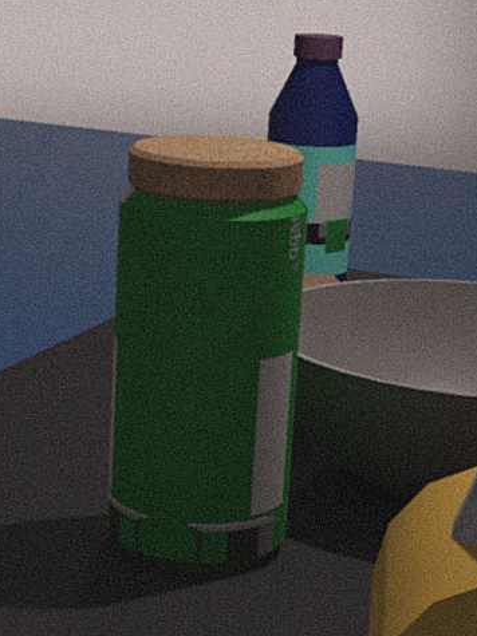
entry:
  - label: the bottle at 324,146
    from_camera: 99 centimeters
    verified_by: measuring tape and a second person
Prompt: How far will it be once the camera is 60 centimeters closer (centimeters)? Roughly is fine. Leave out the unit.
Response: 39

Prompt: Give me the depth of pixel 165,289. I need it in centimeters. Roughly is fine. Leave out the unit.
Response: 57

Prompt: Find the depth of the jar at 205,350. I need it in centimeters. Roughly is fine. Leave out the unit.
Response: 57

